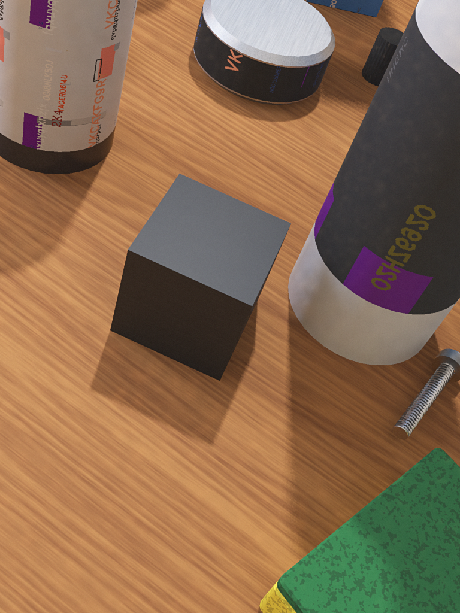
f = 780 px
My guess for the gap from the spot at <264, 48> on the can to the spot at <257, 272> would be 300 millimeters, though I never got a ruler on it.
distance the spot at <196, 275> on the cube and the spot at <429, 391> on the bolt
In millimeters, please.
126
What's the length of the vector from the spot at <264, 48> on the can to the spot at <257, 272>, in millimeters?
195
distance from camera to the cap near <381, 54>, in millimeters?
509
